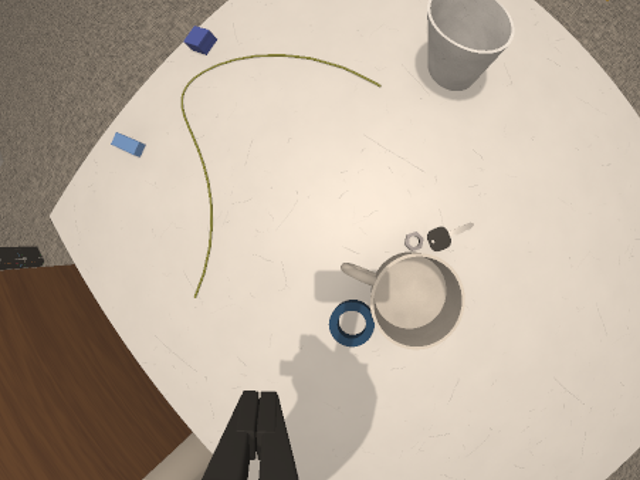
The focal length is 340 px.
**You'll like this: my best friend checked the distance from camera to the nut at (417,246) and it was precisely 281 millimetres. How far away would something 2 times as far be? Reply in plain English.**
It works out to 562 millimetres.

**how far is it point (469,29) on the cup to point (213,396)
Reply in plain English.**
I get 433 millimetres.

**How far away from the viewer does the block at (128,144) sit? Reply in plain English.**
The depth is 322 millimetres.

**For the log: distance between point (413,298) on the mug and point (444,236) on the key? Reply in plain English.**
It comes to 60 millimetres.

